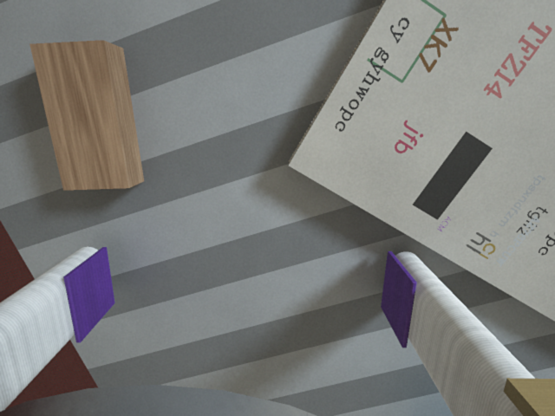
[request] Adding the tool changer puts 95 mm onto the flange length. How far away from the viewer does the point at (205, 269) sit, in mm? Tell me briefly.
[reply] Roughly 118 mm from the viewpoint.
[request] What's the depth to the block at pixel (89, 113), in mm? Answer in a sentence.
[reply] The camera is 92 mm from the block at pixel (89, 113).
